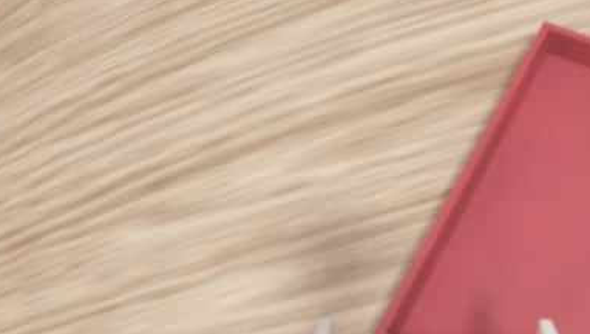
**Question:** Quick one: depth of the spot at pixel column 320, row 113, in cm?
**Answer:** 28.3 cm

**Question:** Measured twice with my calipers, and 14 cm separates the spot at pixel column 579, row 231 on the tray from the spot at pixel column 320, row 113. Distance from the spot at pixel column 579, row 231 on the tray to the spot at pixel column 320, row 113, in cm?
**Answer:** 14 cm

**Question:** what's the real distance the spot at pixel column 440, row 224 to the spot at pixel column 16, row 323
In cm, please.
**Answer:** 25.6 cm

